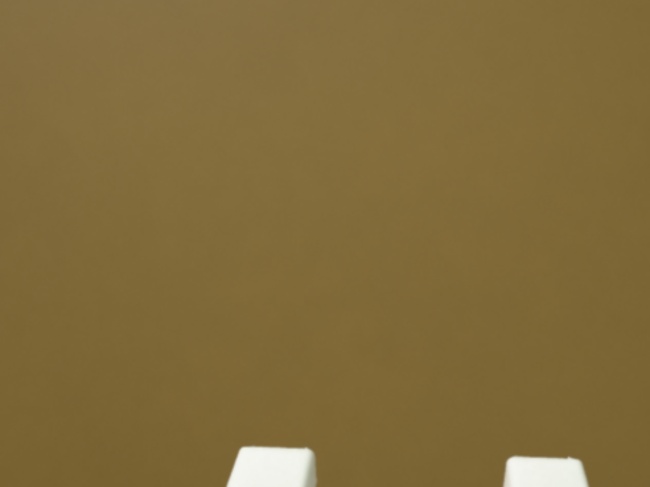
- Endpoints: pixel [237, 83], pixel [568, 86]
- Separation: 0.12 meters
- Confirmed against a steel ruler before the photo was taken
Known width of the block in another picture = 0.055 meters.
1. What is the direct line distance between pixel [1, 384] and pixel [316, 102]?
Straight line: 0.169 meters.
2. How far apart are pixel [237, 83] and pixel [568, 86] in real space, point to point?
0.12 meters, going by the figure you gave.
